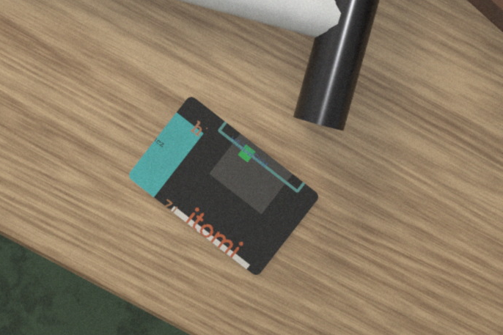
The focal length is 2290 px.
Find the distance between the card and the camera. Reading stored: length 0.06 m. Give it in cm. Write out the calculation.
Real size: about 6.0 cm (from the question)
Edges: (158, 135), (288, 236)
Apparent size = sqrt((288 - 158)^2 + (236 - 135)^2) = 165 px
Depth = focal length * real size / apparent size = 2290 * 6.0 / 165 = 83.3 cm
